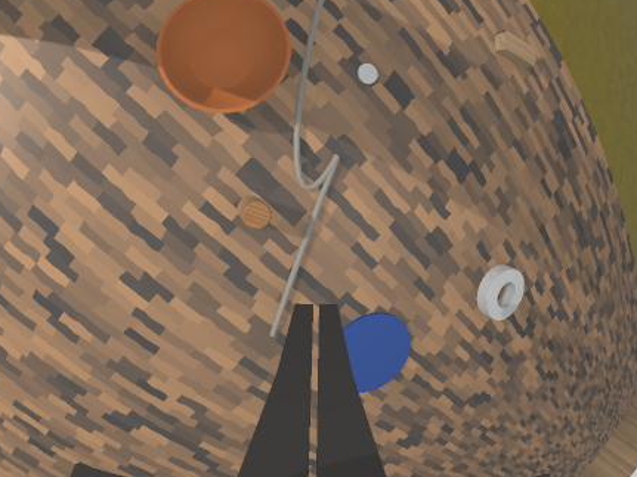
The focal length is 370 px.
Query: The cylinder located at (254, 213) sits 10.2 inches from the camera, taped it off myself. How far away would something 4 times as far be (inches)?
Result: 40.8 inches.
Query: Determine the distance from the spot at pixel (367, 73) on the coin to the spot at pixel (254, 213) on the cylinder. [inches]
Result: 6.2 inches.
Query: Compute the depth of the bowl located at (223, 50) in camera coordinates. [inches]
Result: 10 inches.
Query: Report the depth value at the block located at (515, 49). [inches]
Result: 12.7 inches.
